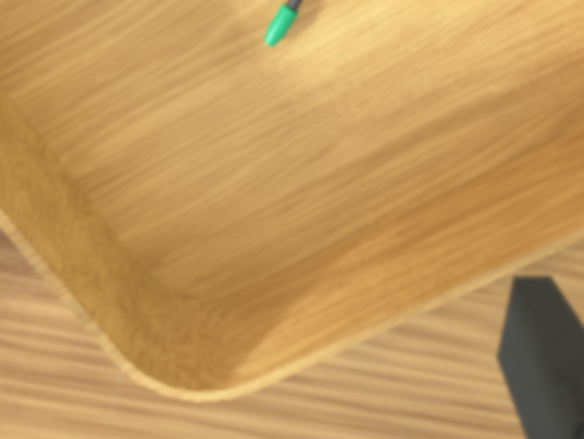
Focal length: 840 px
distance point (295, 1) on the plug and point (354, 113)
about 2.8 inches
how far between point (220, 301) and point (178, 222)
about 2.2 inches
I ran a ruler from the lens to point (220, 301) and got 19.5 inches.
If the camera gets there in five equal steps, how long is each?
3.9 inches
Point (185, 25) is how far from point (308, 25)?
about 2.4 inches
